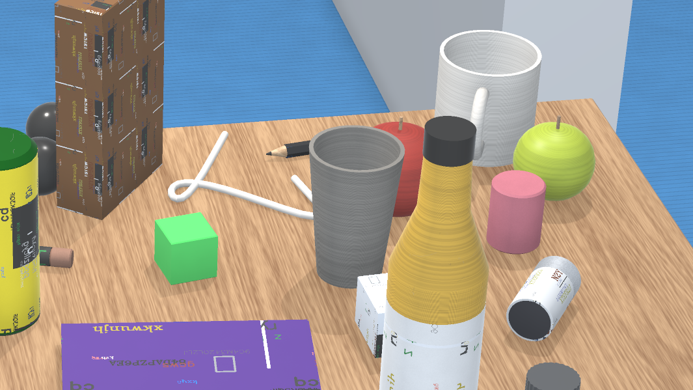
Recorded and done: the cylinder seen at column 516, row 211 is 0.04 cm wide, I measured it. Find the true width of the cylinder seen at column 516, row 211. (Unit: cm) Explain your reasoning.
0.04 cm can't be right, so I'll go by the picture.
Distance ≈ 171.7 cm
Edges: (489, 209), (542, 214)
Apparent span = sqrt((542 - 489)^2 + (214 - 209)^2) = 53 px
Focal length ≈ 2430 px
Physical span = distance * apparent span / focal length = 171.7 * 53 / 2430 = 3.7 cm
